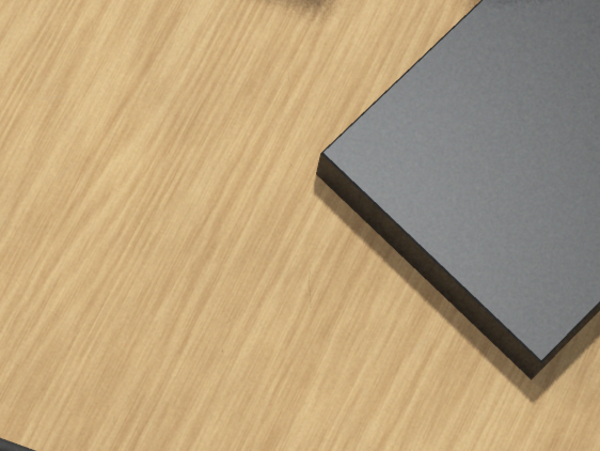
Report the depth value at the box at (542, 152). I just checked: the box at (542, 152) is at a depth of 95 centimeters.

95 centimeters

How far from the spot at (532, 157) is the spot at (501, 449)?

about 9.9 centimeters

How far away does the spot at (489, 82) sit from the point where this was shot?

about 95.6 centimeters

